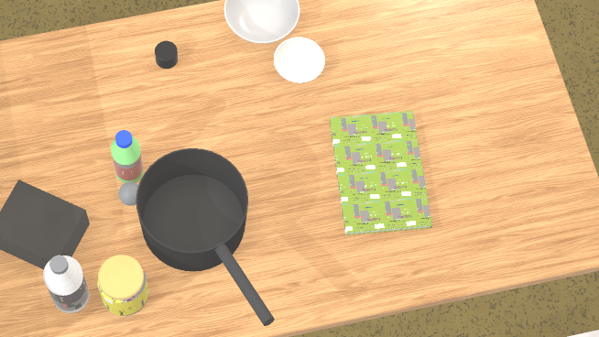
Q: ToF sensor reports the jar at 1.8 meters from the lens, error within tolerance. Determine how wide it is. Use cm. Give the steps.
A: Depth ≈ 180.0 cm (from the question)
Edges: (99, 289), (146, 280)
Span in the image = sqrt((146 - 99)^2 + (289 - 280)^2) = 48 px
Focal length ≈ 1200 px
Physical span = depth * span in the image / focal length = 180.0 * 48 / 1200 = 7.2 cm
